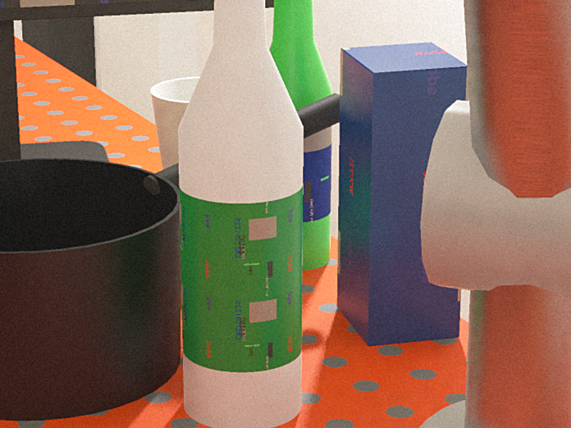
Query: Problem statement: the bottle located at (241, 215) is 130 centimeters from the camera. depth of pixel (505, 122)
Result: 109.8 centimeters
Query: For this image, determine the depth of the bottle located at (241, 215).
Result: 130 centimeters
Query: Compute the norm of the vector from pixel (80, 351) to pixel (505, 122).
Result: 44.5 centimeters
